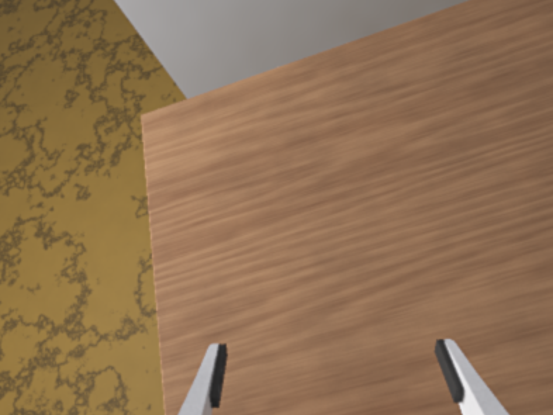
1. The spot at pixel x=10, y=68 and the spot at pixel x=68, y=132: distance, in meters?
0.482
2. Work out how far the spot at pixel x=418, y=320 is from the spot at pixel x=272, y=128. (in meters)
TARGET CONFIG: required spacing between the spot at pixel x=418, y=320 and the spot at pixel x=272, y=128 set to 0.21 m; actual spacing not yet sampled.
0.213
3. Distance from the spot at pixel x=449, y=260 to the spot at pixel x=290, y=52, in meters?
0.424
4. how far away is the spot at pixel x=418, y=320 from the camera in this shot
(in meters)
0.32
